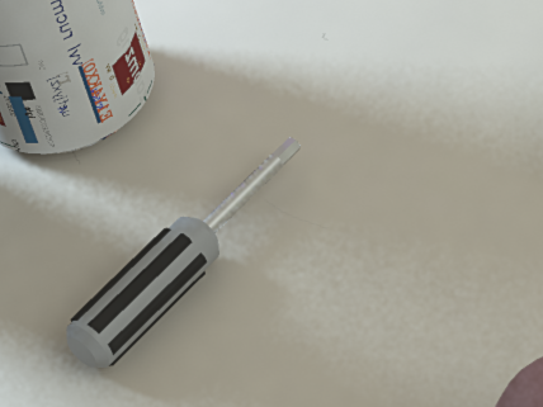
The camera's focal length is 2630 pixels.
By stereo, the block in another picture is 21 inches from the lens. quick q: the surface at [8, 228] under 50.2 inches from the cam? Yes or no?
Yes.
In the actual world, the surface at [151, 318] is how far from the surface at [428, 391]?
Looks like 3.9 inches.
